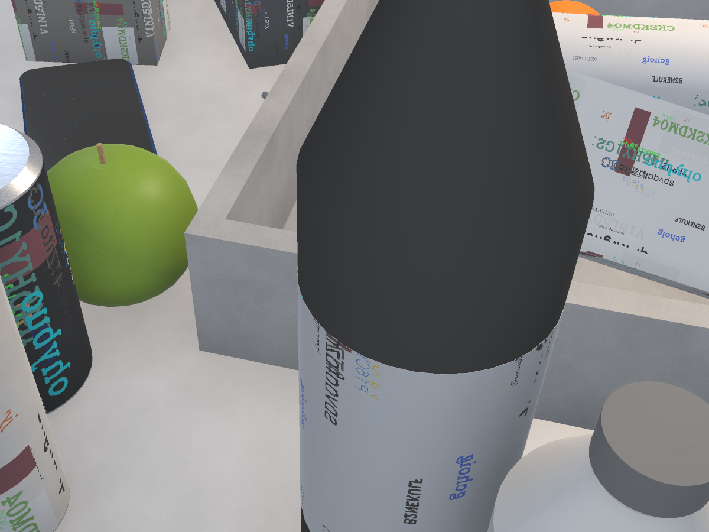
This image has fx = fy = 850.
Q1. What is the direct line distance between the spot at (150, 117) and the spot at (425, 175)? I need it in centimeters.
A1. 42.4

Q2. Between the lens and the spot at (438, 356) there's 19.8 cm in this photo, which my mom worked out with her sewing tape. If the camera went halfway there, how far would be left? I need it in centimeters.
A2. 9.9

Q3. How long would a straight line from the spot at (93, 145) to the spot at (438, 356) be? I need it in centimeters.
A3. 36.2

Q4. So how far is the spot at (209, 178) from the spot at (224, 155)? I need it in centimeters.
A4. 2.5

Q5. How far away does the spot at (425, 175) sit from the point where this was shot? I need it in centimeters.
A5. 17.4

